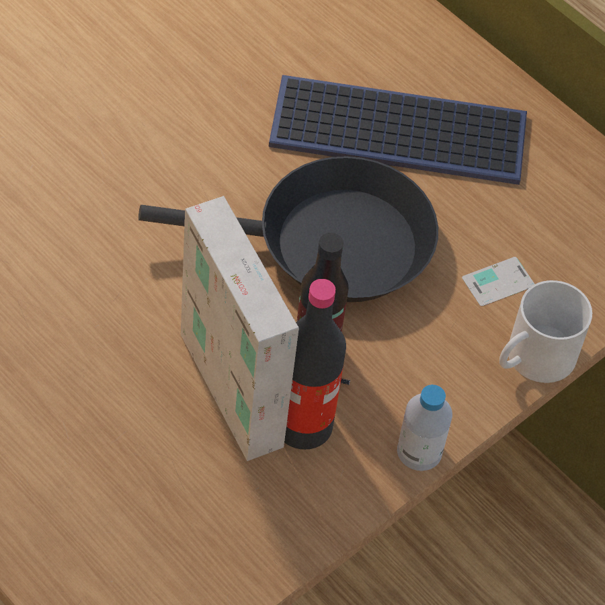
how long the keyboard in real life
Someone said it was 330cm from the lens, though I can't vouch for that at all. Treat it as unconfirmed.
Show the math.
Distance ~ 269.7 cm
Opposite edges: (275, 110), (523, 147)
Size in the image = sqrt((523 - 275)**2 + (147 - 110)**2) = 251 px
Focal length ~ 1890 px
Actual size = distance * size in the image / focal length = 269.7 * 251 / 1890 = 35.8 cm
